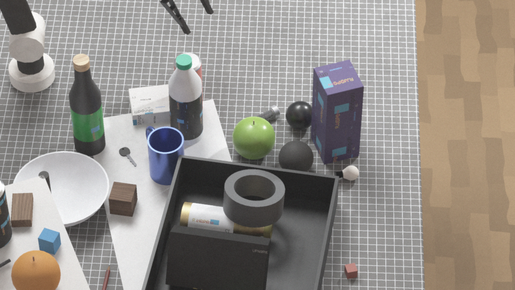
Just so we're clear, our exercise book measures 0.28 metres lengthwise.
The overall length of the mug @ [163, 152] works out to 0.11 metres.
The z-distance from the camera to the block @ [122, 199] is 3.09 metres.
